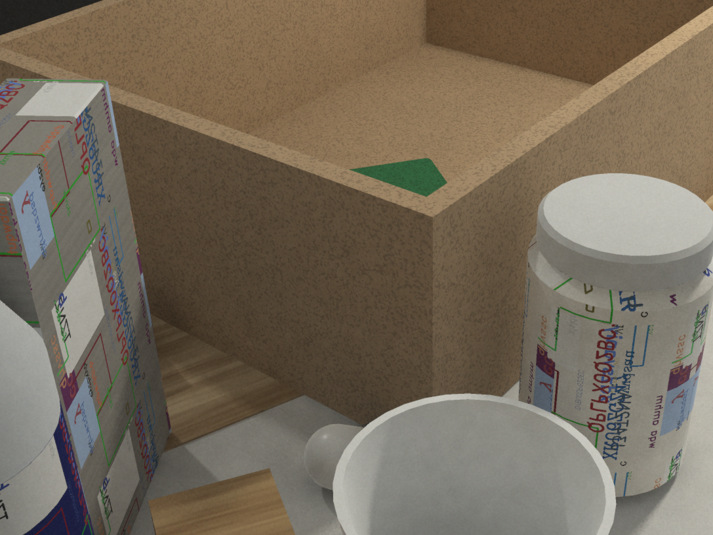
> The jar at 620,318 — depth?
35.9 centimeters or so.
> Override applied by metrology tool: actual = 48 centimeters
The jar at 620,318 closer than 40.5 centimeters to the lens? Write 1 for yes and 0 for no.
0
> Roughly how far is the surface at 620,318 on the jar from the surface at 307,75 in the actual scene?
I get 57.1 centimeters.
